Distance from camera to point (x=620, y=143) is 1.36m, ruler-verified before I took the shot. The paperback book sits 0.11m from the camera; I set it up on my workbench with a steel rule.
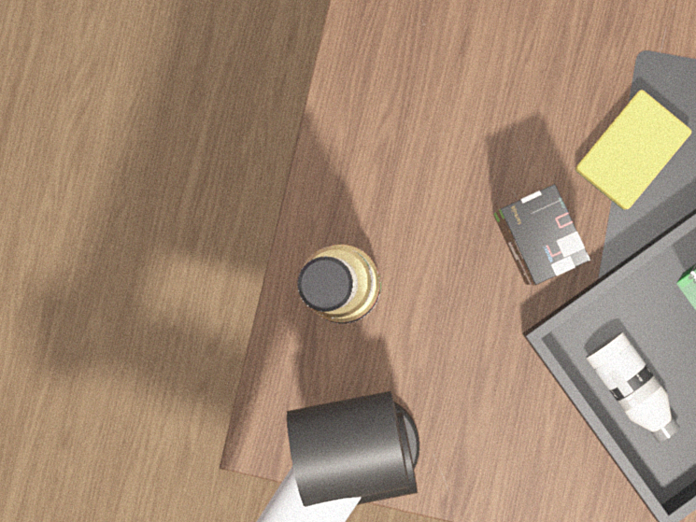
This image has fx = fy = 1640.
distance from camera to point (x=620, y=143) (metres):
1.36
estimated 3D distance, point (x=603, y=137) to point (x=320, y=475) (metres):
0.47
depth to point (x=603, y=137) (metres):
1.36
